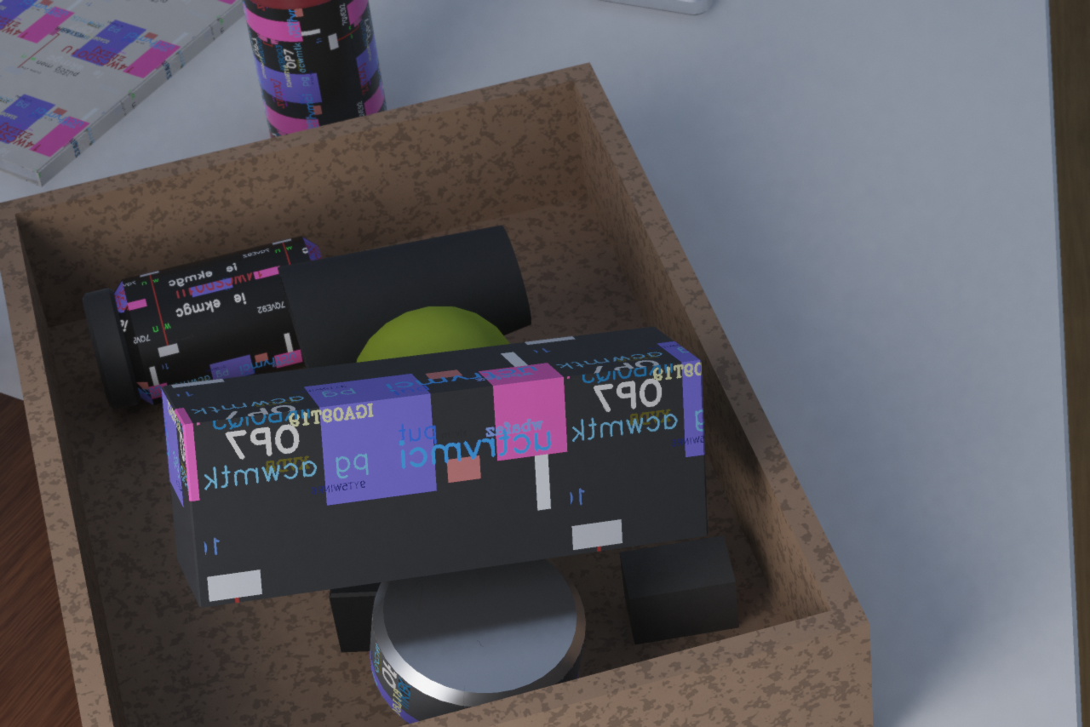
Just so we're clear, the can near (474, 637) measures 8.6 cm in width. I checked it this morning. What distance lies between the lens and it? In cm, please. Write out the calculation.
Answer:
Physical span = 8.6 cm (from the question)
Endpoints: (371, 656), (585, 625)
Span in the image = √((585 - 371)² + (656 - 625)²) = 216 px
Focal length ≈ 2710 px
Distance = focal length × physical span / span in the image = 2710 × 8.6 / 216 = 107.9 cm
